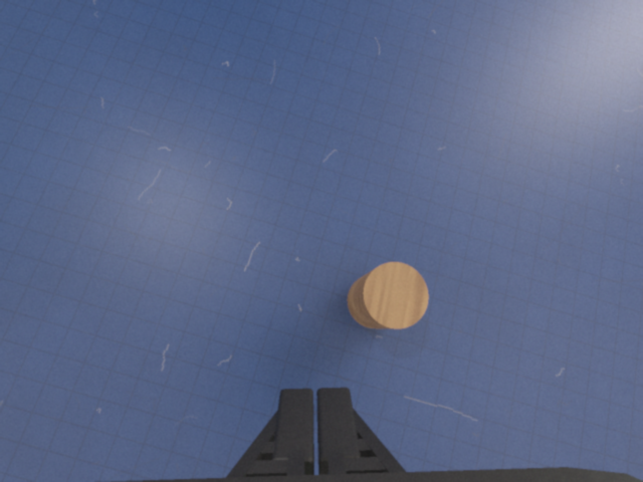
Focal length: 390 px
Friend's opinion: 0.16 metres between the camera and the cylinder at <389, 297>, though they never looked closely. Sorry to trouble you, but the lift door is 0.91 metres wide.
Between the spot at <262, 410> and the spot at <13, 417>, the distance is 0.13 metres.
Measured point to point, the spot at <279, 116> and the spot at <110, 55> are 0.12 metres apart.
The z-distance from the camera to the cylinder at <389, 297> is 0.19 metres.
